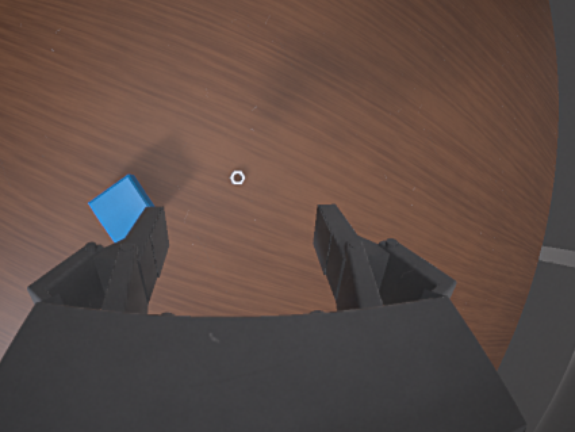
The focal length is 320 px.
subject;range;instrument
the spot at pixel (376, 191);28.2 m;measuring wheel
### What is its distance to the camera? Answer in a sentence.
It looks closer to 28.2 cm, so I'd double-check that 28.2 m.

